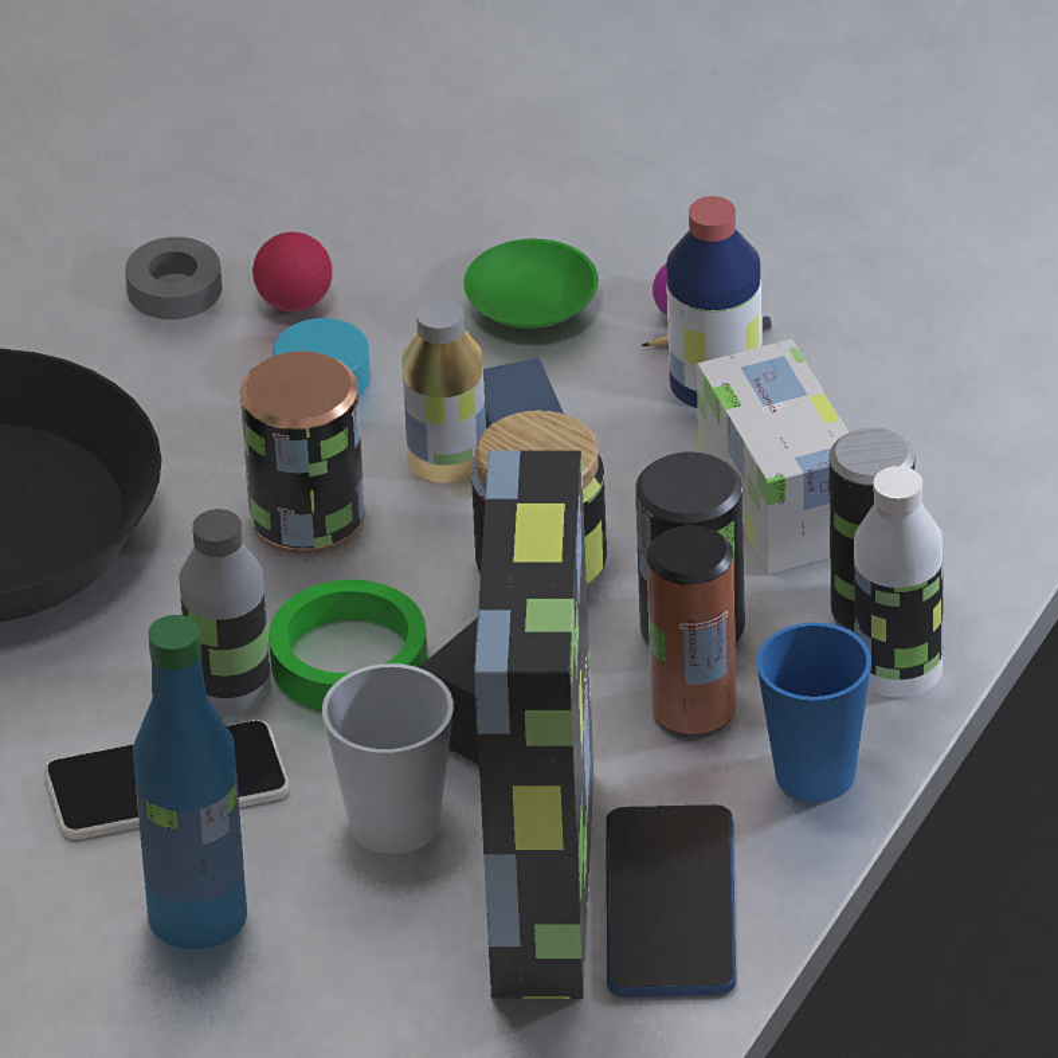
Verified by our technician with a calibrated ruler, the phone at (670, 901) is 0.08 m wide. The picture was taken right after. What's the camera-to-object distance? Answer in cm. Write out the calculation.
Physical span = 8.0 cm, as given
Endpoints: (608, 901), (734, 900)
Span in pixels = sqrt((734 - 608)**2 + (901 - 900)**2) = 126 px
Focal length ~ 8110 px
Depth = focal length * physical span / span in pixels = 8110 * 8.0 / 126 = 514.9 cm
